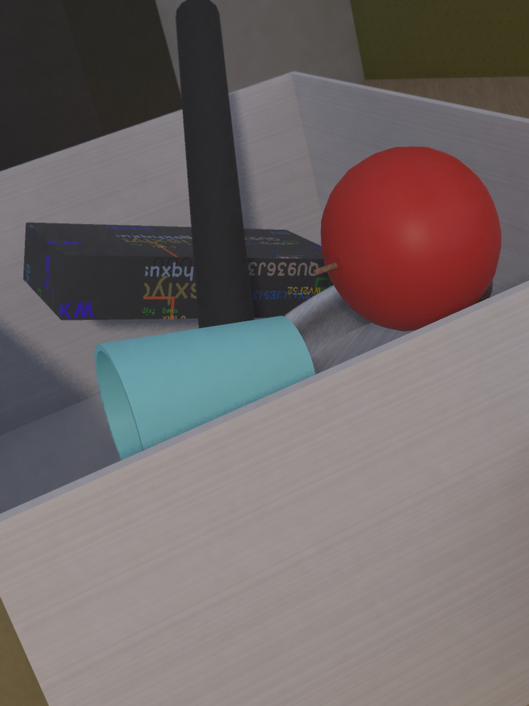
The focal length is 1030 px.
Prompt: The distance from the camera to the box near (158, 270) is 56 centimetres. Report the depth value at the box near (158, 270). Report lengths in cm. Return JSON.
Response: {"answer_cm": 56}

